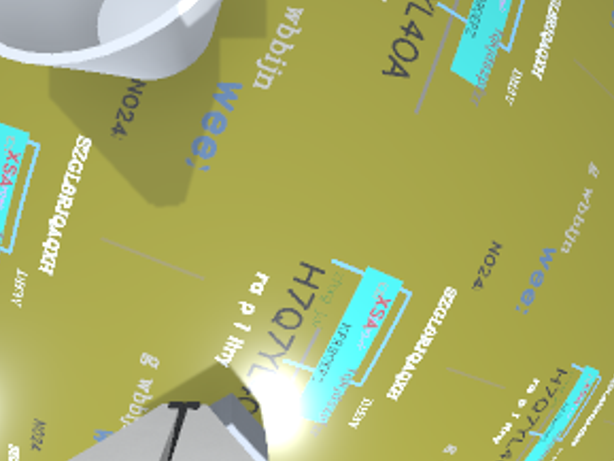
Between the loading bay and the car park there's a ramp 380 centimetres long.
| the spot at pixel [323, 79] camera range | 19.7 centimetres. |
